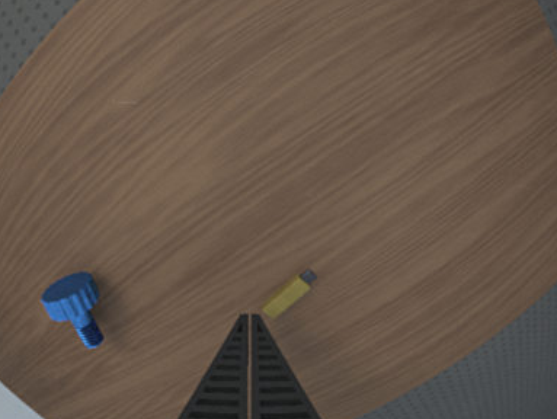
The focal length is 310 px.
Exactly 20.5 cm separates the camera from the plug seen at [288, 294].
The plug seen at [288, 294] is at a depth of 20.5 cm.
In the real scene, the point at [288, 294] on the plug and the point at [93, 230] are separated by 14.1 cm, point to point.
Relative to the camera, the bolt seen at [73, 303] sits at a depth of 16.6 cm.
